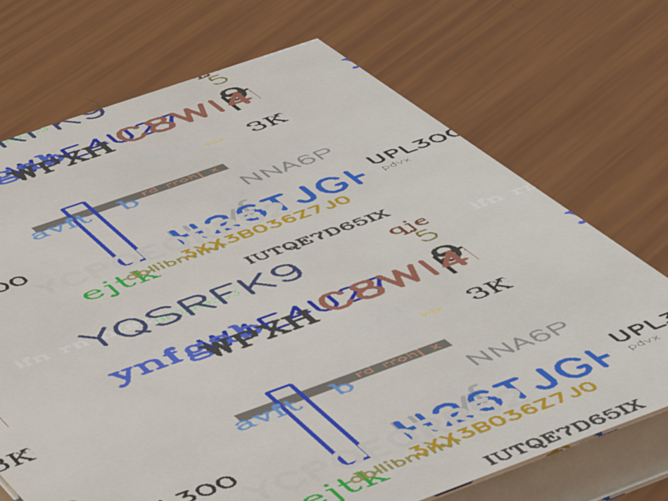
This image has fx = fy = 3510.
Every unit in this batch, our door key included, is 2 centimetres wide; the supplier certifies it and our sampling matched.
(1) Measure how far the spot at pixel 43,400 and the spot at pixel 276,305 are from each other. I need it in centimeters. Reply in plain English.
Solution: Close to 5.7 centimeters.
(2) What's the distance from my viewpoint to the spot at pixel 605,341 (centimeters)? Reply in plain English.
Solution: It's 72.4 centimeters away.
